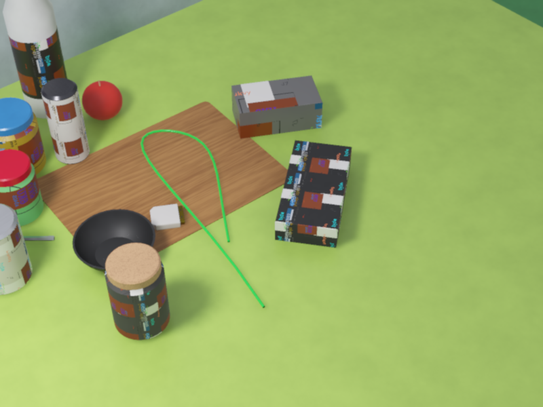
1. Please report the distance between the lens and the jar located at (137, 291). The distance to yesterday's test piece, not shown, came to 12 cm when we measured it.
106.9 cm
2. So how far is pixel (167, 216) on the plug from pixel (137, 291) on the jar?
22.8 cm
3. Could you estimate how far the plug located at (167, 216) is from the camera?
127.9 cm
